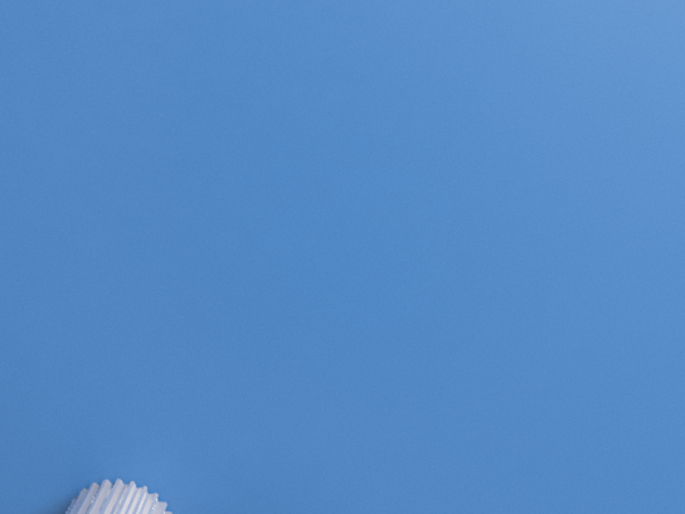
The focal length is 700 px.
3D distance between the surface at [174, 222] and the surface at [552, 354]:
8 cm
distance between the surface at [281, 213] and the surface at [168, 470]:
6 cm
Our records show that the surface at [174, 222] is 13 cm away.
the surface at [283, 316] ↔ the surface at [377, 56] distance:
5 cm
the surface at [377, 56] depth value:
12 cm
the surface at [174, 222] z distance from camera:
13 cm
